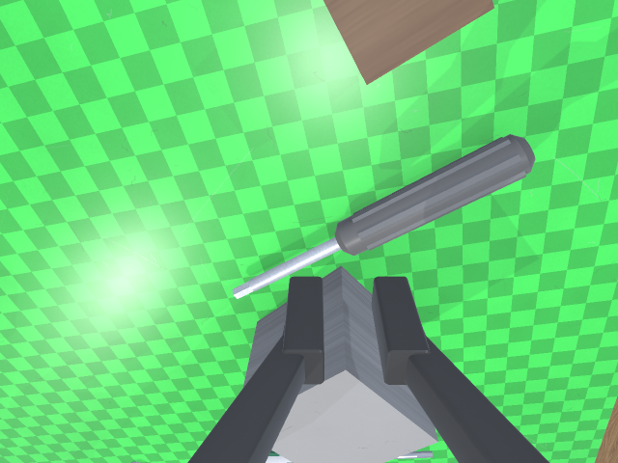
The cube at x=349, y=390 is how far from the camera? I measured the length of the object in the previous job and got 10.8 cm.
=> 13.4 cm
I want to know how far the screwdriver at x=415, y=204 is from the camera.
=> 13.9 cm
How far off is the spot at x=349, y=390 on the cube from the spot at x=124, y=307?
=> 12.8 cm
